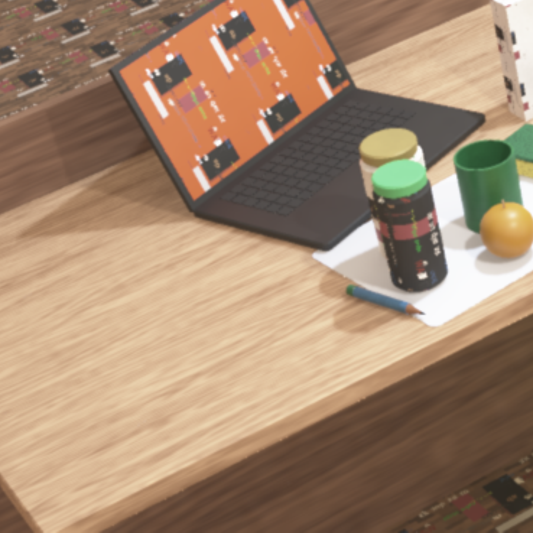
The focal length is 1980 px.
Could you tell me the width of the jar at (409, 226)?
6 cm
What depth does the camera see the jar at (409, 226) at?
217 cm
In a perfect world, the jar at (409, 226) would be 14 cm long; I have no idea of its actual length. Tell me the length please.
15 cm
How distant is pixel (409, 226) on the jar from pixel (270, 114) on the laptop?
45 cm
